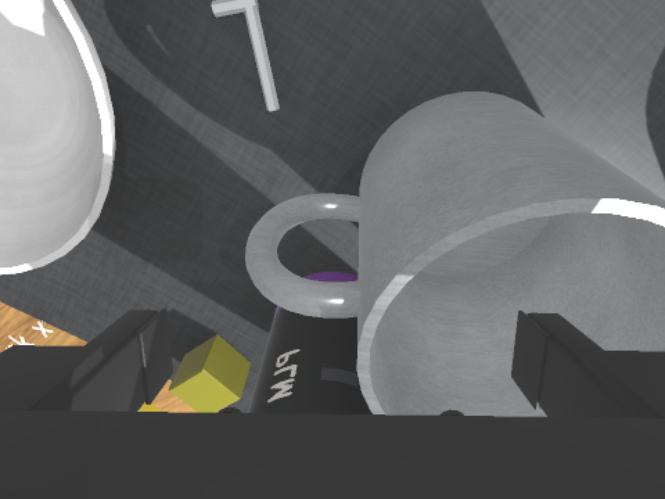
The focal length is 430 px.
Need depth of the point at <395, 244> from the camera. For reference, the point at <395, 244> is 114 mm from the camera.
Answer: 114 mm.
